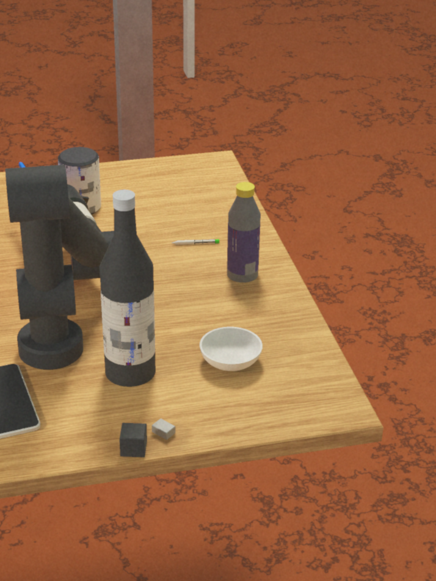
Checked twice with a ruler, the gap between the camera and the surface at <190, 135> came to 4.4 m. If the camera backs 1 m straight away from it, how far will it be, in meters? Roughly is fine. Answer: 5.4
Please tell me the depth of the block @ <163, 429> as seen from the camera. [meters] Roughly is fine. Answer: 1.5
